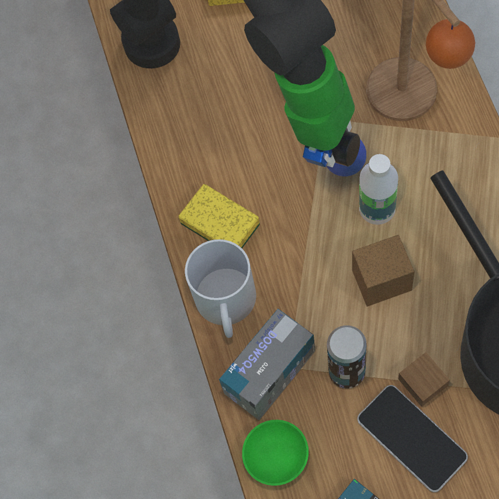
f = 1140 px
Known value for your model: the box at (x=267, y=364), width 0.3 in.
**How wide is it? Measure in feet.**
It looks closer to 0.3 ft, so I'd double-check that 0.3 in.

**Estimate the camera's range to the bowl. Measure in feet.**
approx. 5.3 ft

